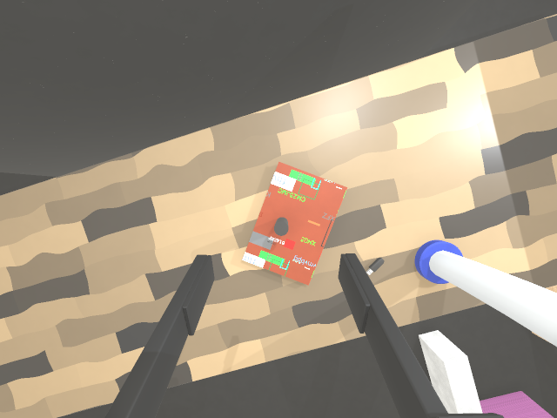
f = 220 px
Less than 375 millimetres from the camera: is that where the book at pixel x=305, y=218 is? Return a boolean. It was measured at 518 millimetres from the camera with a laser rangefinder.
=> false
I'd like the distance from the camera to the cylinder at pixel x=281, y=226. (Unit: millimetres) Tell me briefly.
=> 434 millimetres.
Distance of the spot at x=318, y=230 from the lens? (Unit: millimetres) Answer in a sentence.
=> The depth is 519 millimetres.
